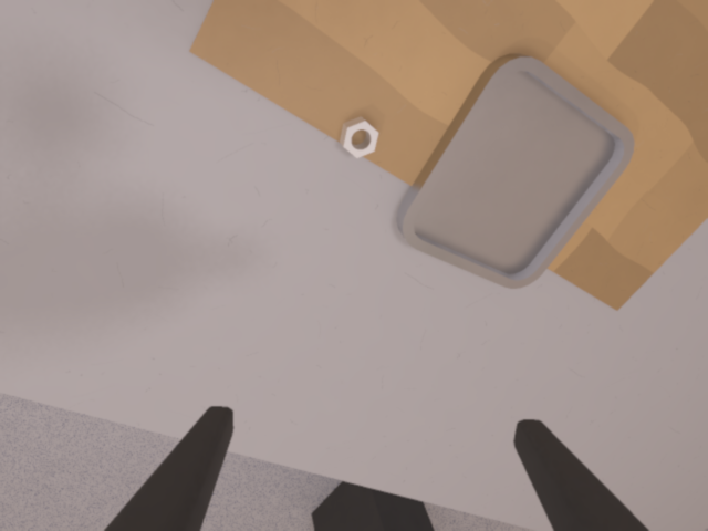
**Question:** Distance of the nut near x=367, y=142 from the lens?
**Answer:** roughly 11.3 inches

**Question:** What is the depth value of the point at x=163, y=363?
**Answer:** roughly 13.5 inches

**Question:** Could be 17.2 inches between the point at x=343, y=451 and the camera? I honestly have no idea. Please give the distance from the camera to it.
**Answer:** roughly 17.6 inches

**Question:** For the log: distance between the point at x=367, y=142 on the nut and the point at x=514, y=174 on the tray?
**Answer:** roughly 4.4 inches

